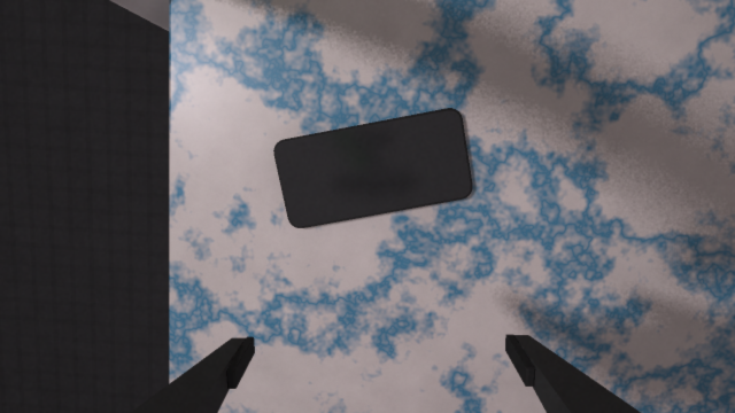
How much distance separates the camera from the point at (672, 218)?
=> 33.4 centimetres
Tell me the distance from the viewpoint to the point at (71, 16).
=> 90.2 centimetres
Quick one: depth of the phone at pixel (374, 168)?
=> 32.3 centimetres
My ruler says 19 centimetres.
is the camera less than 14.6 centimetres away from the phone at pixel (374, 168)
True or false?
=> false
